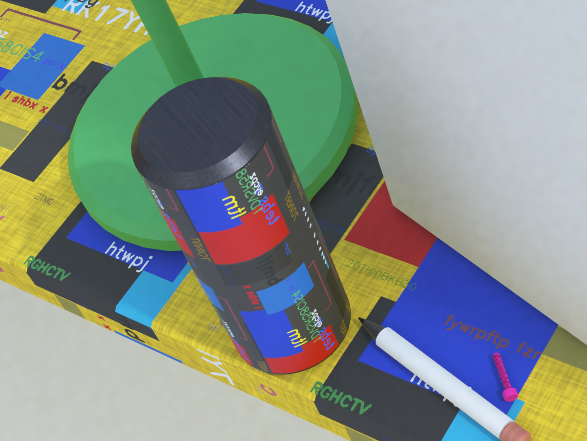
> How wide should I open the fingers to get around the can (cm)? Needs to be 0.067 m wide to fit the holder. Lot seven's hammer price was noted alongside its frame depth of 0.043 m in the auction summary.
5.2 cm.
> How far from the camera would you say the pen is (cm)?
51.9 cm.
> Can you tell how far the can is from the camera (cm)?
47 cm.
